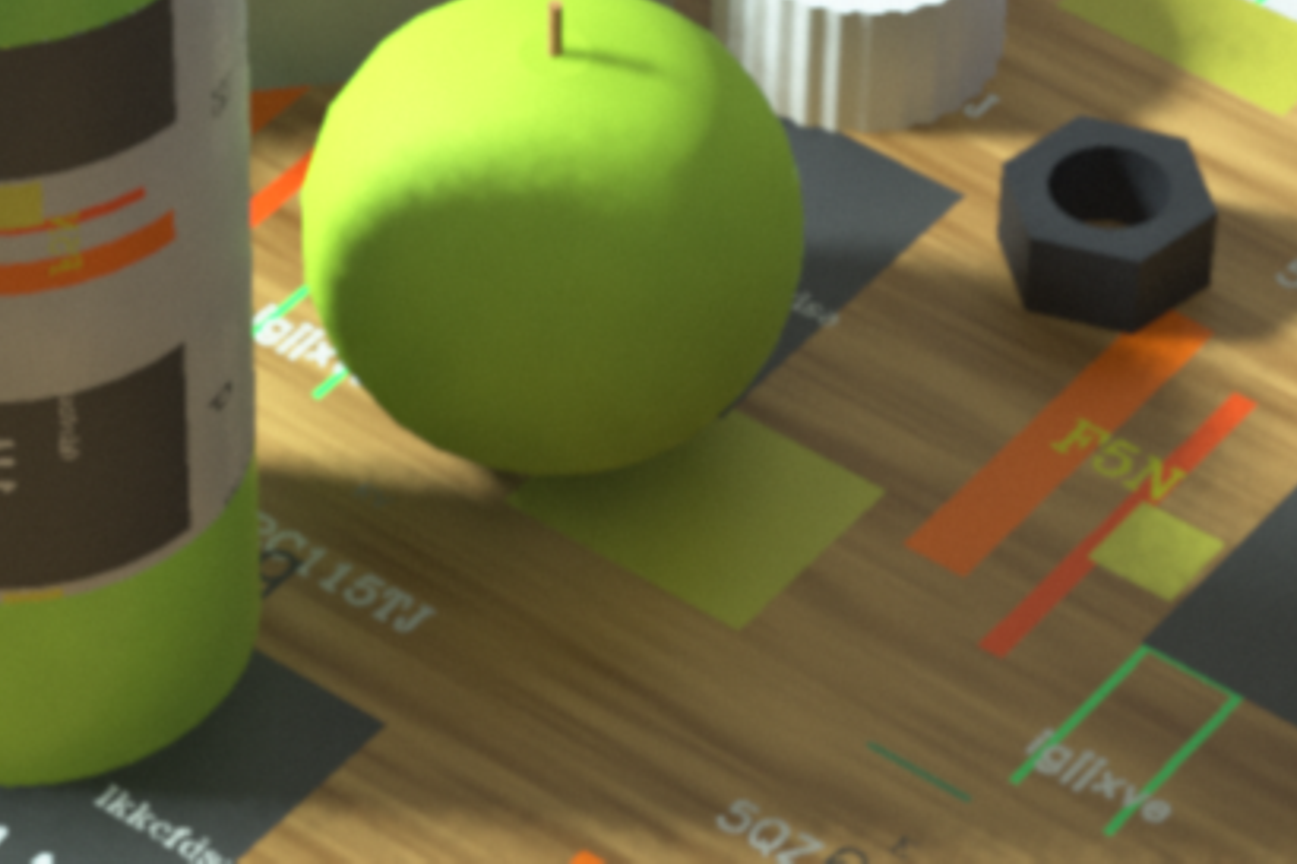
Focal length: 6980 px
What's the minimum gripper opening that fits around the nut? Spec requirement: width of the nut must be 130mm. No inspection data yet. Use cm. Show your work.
Distance ≈ 115.2 cm
Edges: (999, 202), (1213, 248)
Size in the image = sqrt((1213 - 999)^2 + (248 - 202)^2) = 219 px
Actual size = distance * size in the image / focal length = 115.2 * 219 / 6980 = 3.6 cm
